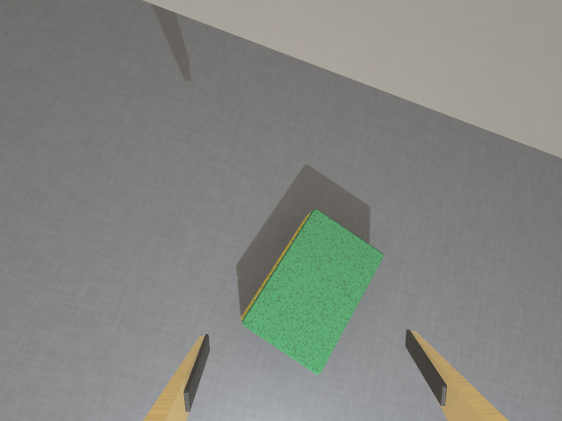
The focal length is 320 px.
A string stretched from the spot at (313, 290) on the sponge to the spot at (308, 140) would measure 13.9 cm.
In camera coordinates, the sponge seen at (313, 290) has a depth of 24.3 cm.
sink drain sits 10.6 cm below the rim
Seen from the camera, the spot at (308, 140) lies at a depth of 30.3 cm.
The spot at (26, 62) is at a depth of 27.9 cm.
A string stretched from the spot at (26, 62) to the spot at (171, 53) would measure 12.1 cm.
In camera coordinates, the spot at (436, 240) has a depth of 30 cm.
